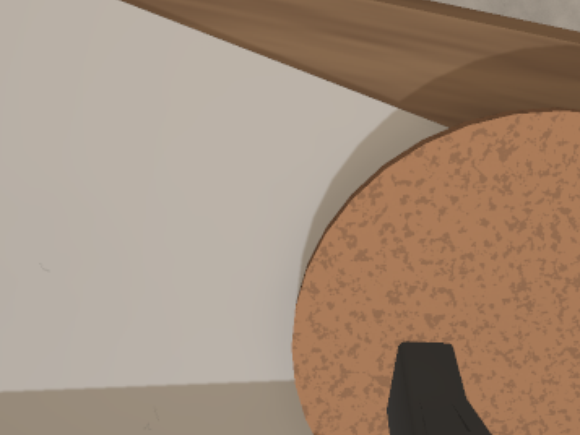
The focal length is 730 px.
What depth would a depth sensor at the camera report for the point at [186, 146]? Maybe 13.8cm.
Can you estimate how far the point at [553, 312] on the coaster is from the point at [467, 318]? It's about 1.6cm.
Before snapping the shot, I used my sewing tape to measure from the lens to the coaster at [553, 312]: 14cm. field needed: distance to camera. I'll go with the given 14cm.
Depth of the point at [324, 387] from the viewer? 14.8cm from the camera.
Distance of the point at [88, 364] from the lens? 15.5cm from the camera.
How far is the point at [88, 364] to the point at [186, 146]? I get 5.3cm.
